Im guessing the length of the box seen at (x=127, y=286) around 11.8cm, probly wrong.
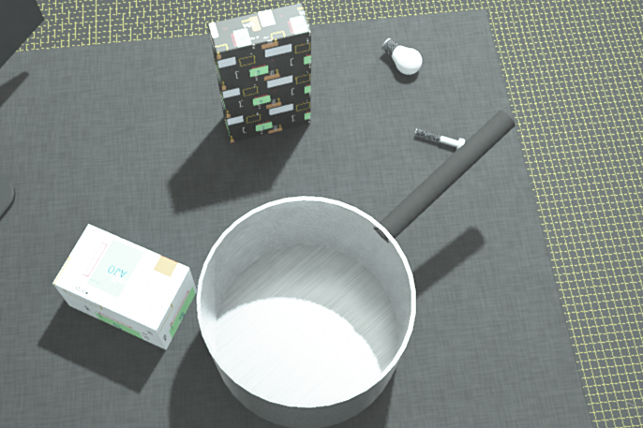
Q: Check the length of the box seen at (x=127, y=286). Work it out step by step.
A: Distance from the camera ≈ 87.5 cm
Edge pixels: (68, 259), (184, 312)
Apparent span = √((184 − 68)² + (312 − 259)²) = 128 px
Focal length ≈ 880 px
Actual span = distance from the camera × apparent span / focal length = 87.5 × 128 / 880 = 12.7 cm
